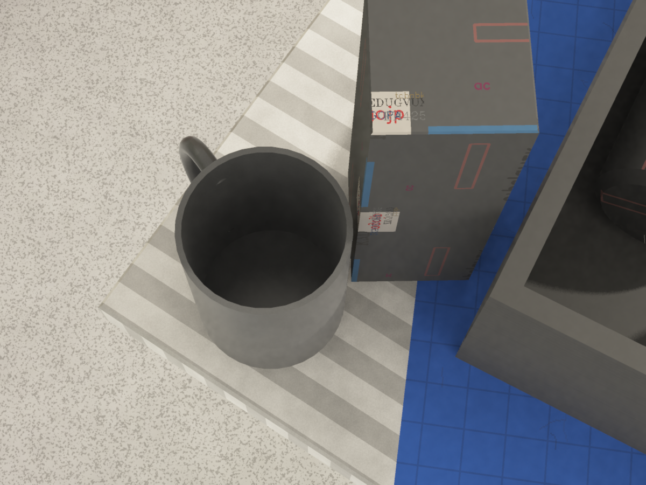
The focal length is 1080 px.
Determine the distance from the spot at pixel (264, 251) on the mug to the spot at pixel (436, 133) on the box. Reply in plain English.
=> The vector from the spot at pixel (264, 251) on the mug to the spot at pixel (436, 133) on the box has a length of 8.3in.
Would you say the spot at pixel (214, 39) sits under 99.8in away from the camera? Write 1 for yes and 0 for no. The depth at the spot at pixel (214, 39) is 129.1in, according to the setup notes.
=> 0
